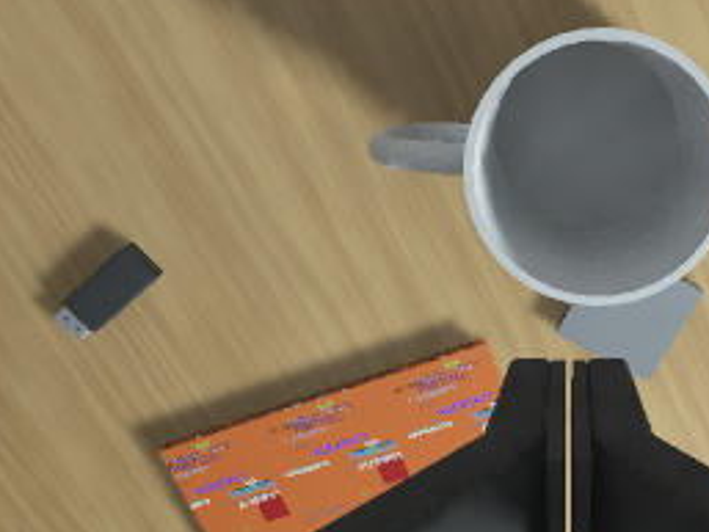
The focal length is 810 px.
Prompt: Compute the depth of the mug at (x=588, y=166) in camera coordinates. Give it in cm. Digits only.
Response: 33

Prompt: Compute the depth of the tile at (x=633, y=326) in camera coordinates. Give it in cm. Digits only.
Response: 33.8

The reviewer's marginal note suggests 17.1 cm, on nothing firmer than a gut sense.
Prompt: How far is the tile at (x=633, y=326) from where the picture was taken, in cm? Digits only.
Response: 33.8

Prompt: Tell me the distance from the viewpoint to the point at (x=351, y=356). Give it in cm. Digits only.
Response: 38

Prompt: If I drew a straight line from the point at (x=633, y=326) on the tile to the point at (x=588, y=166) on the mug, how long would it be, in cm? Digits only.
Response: 7.2

